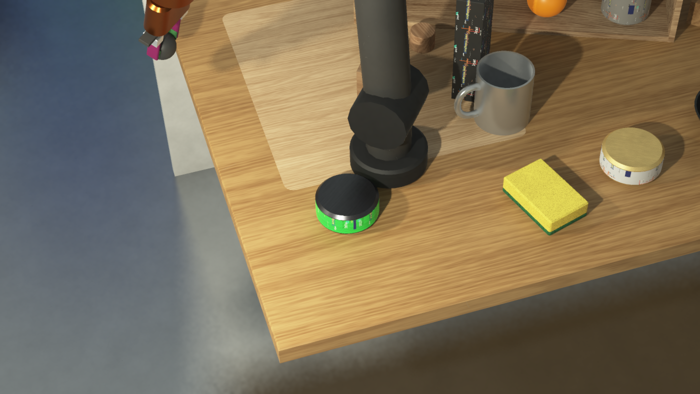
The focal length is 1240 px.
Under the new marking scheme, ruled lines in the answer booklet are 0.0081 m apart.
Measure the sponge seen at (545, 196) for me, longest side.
0.1 m
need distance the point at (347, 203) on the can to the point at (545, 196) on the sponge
0.26 m
